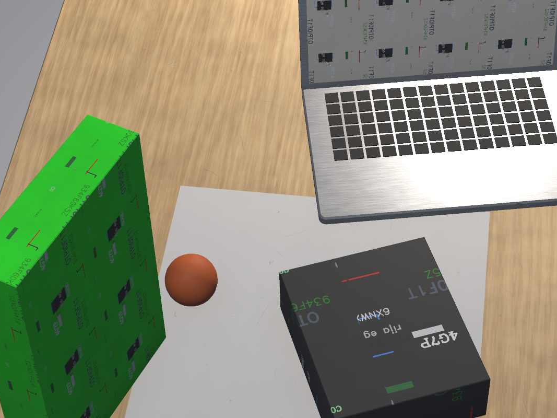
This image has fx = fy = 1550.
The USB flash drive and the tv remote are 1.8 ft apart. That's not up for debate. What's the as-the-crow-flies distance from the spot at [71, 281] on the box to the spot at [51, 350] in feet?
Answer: Just about 0.2 ft.
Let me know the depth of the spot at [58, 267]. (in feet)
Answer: The depth is 4.5 ft.
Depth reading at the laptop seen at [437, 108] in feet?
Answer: About 6.1 ft.
